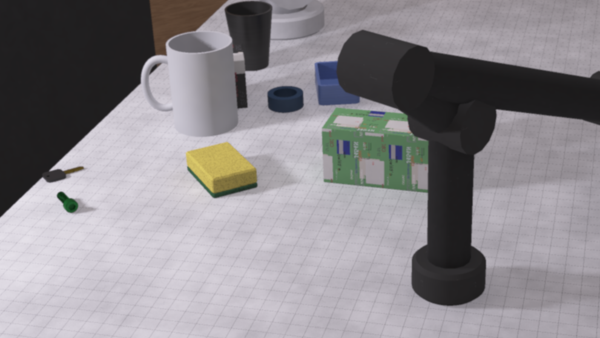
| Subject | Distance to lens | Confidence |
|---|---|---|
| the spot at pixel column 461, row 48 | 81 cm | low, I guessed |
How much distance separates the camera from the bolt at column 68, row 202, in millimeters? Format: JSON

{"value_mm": 1248}

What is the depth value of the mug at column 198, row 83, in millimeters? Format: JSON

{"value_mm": 1392}

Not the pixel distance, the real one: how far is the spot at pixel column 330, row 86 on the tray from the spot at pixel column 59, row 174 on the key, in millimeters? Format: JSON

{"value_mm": 382}

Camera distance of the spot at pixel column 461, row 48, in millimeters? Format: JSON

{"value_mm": 1671}

